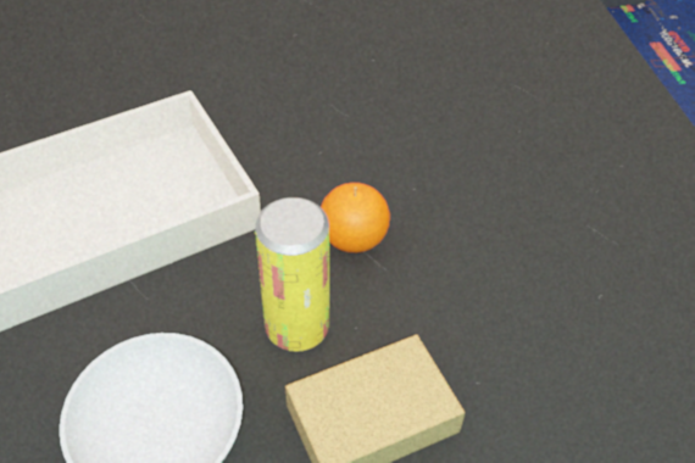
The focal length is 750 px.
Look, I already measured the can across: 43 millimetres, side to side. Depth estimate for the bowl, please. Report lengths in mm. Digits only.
495
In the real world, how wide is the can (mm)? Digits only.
43
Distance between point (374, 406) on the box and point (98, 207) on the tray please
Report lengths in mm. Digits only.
287
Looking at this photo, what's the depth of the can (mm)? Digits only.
457
